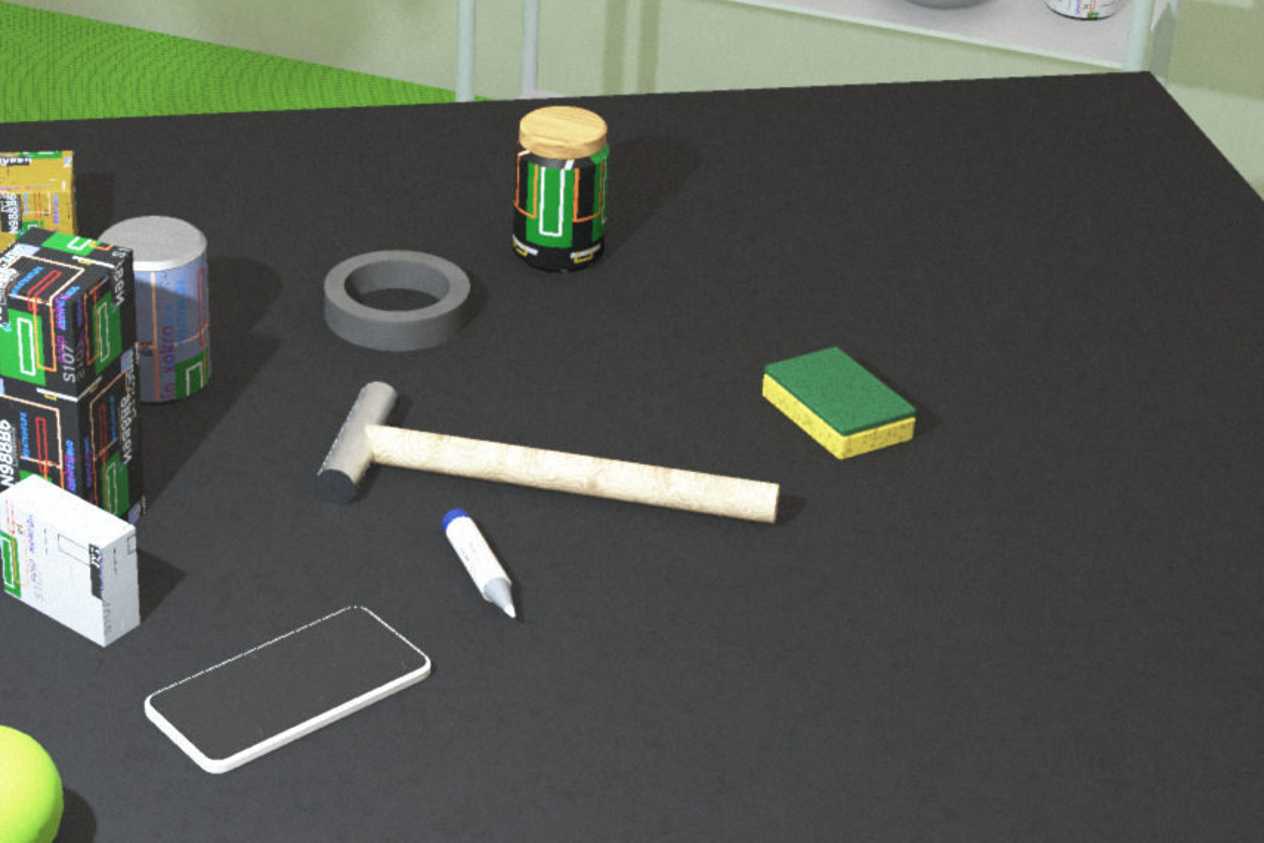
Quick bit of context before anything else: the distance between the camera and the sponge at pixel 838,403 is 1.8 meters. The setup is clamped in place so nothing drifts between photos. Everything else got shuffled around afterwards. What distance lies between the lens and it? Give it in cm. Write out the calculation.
Depth ≈ 180.0 cm, as given
No estimate is needed, so the answer is 180.0 cm.
